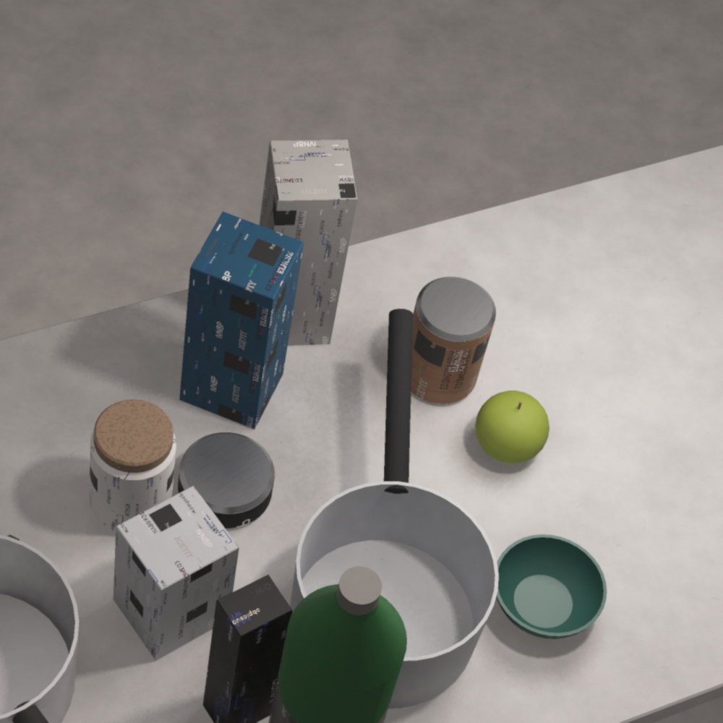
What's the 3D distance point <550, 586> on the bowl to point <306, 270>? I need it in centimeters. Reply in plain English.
The distance is about 36 cm.

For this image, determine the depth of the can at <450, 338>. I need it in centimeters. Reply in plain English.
Its depth is about 171 cm.

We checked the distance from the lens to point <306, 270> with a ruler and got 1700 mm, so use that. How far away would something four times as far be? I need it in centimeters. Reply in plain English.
That would be 680 cm.

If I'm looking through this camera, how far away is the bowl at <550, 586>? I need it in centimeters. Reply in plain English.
167 cm.

